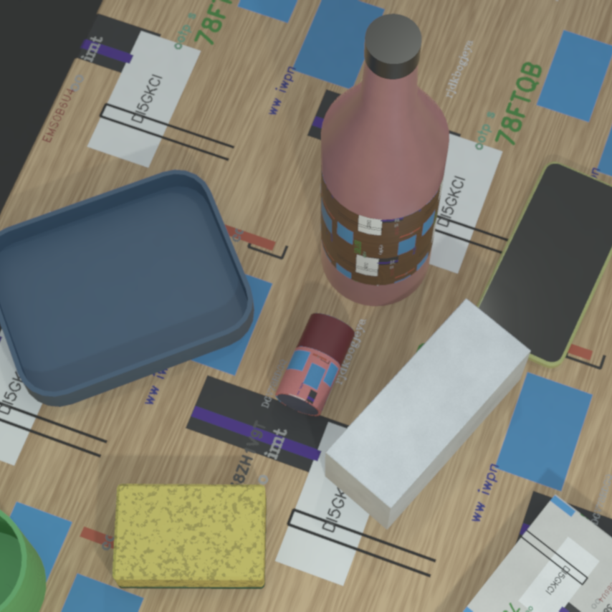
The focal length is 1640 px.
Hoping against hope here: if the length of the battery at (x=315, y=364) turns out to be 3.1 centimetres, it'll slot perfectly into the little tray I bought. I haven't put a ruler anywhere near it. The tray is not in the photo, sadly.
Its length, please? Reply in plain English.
I make the battery at (x=315, y=364) about 6.7 centimetres.

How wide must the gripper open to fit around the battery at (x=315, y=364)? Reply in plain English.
3.2 centimetres or so.

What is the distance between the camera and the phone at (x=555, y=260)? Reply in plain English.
I'd say 113.5 centimetres.

